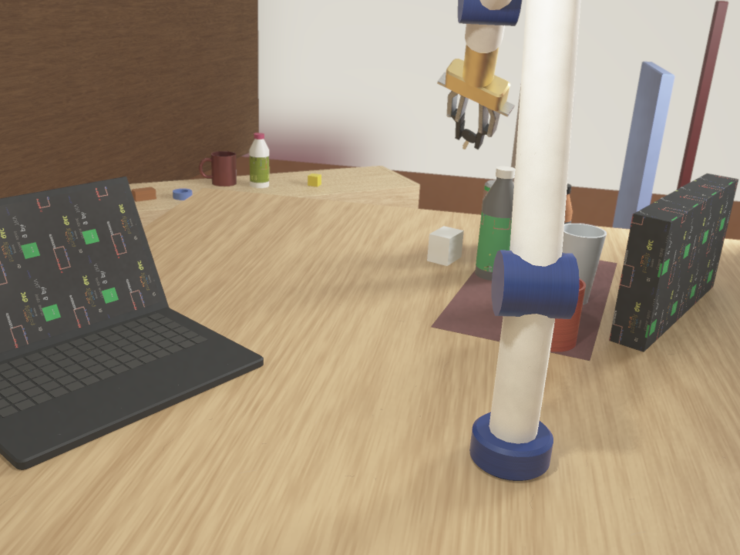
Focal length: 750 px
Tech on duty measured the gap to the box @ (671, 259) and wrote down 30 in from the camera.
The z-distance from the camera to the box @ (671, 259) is 30 in.
